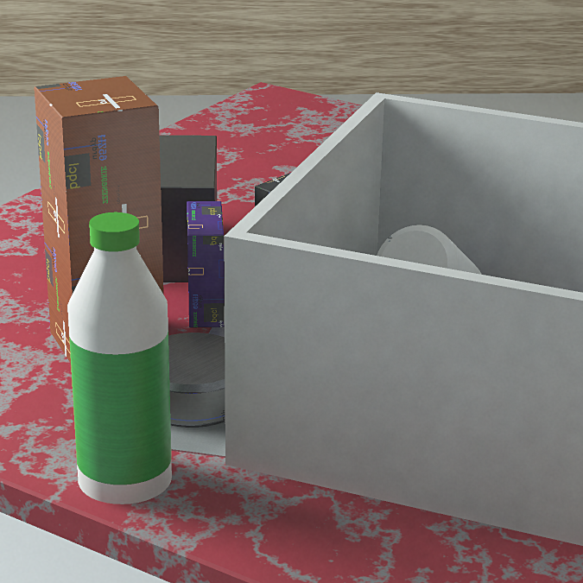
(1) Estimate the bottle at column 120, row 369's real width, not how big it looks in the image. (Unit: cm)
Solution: 6.1 cm
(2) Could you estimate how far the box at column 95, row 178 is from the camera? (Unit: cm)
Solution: 106.8 cm
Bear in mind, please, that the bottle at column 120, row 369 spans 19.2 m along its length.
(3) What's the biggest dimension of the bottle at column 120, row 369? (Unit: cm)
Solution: Roughly 19.2 cm. The 19.2 m figure must have the wrong number or unit.
